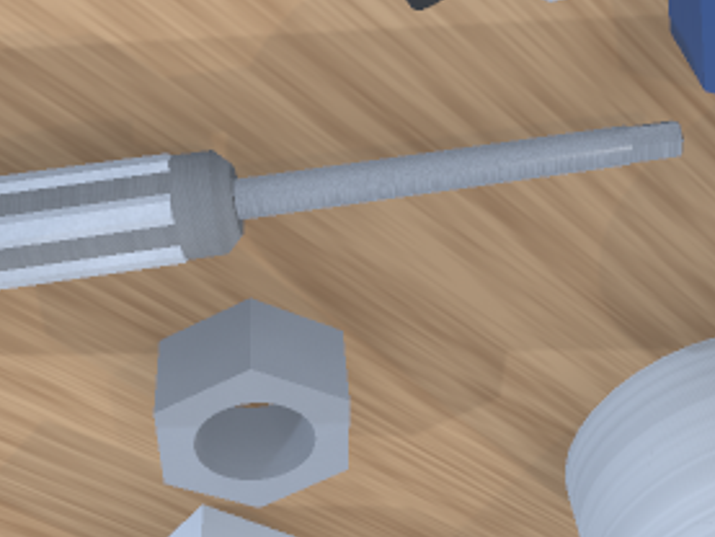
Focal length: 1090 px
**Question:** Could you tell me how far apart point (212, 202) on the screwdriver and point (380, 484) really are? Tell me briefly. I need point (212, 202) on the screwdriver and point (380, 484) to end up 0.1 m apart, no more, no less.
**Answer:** Around 0.11 m, point to point.

